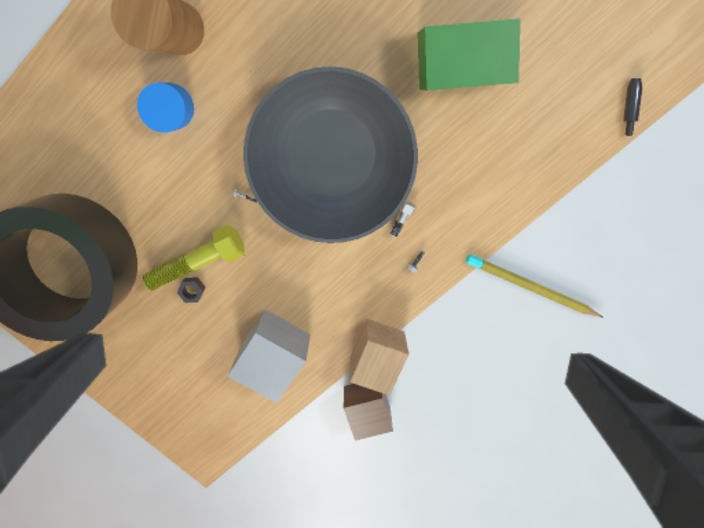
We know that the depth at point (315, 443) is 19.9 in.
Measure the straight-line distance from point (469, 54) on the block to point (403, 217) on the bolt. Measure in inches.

5.1 in

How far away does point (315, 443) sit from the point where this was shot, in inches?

19.9 in

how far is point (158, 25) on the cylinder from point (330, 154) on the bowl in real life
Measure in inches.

5.9 in

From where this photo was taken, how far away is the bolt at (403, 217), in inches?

16.5 in

